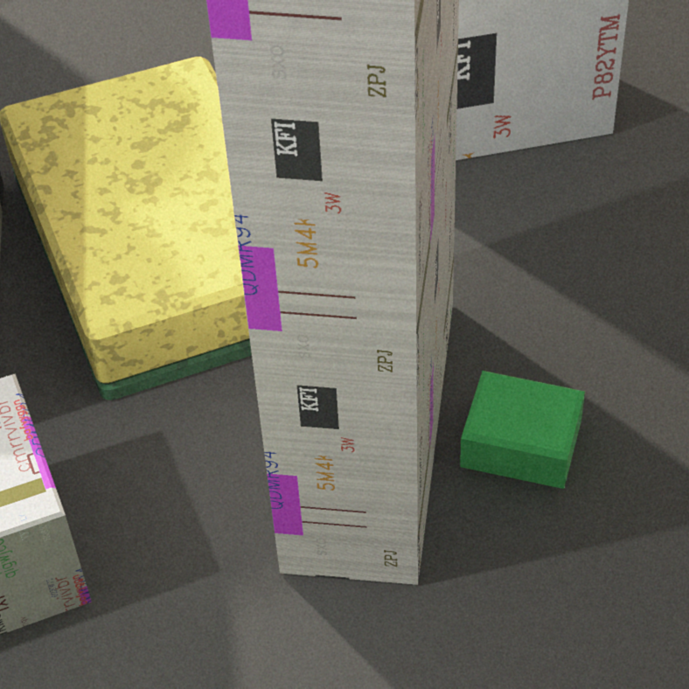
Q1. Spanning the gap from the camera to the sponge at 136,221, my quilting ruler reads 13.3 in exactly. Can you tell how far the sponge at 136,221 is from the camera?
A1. 13.3 in

